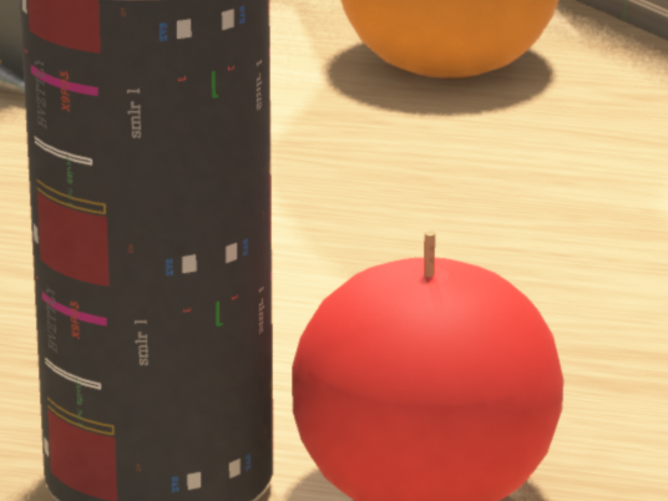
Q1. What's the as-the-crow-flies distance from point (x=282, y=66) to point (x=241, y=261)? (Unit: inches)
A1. 11.5

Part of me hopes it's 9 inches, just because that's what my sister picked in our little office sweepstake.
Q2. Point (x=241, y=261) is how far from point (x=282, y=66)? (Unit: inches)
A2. 11.5

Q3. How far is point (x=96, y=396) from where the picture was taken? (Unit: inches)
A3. 23.3

